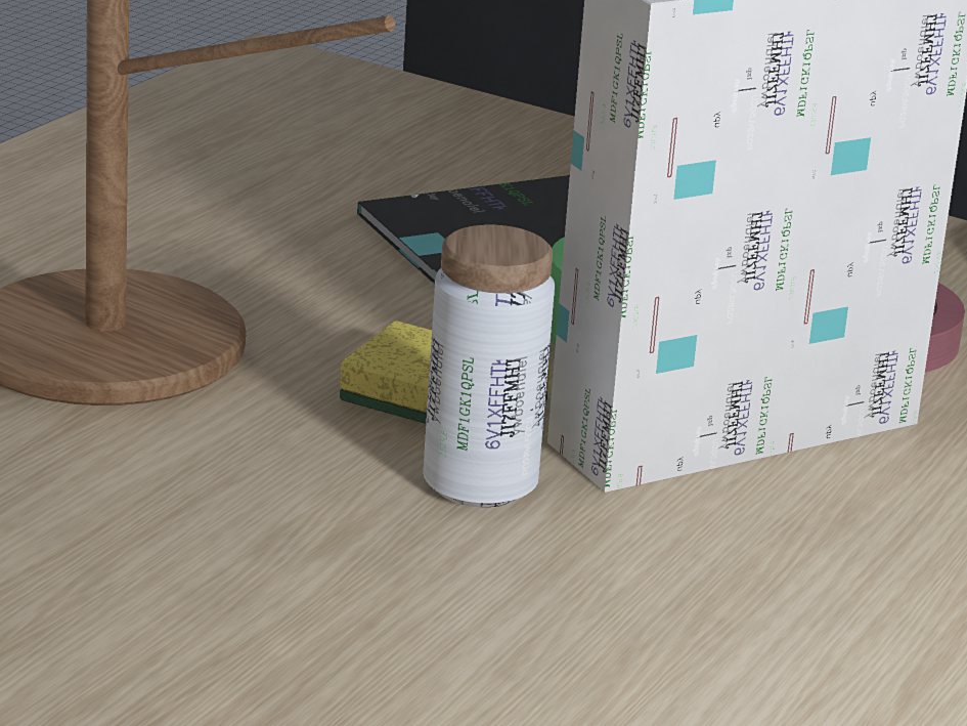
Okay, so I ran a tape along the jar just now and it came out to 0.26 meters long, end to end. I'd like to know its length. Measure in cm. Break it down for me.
Actual size ≈ 26.0 cm (your figure)
Answer: 26.0 cm
